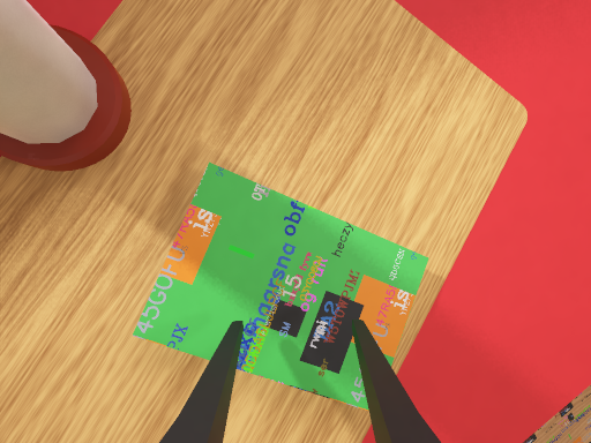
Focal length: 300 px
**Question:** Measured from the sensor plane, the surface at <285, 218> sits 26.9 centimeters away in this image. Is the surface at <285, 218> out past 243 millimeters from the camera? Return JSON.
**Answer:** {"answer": true}

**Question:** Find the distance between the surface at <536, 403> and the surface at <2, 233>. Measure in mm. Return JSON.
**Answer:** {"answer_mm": 595}

